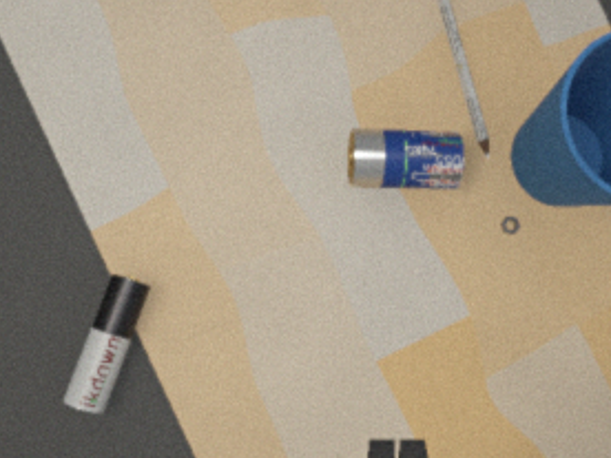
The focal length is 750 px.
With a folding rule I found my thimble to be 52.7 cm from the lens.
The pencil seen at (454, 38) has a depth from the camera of 44.2 cm.
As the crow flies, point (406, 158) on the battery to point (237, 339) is 13.7 cm.
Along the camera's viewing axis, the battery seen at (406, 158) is 40.5 cm out.
